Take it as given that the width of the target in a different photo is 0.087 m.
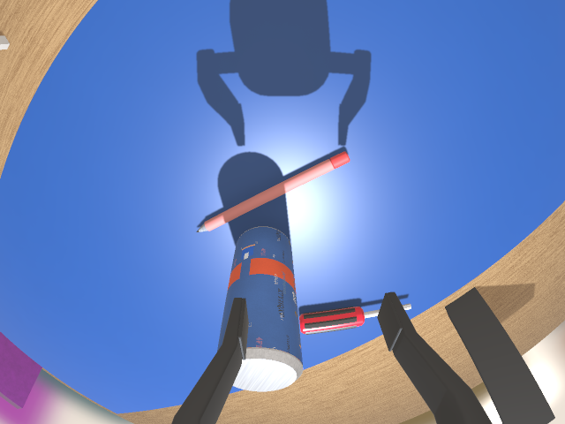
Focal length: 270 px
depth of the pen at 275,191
0.22 m
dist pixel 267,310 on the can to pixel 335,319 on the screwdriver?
0.158 m
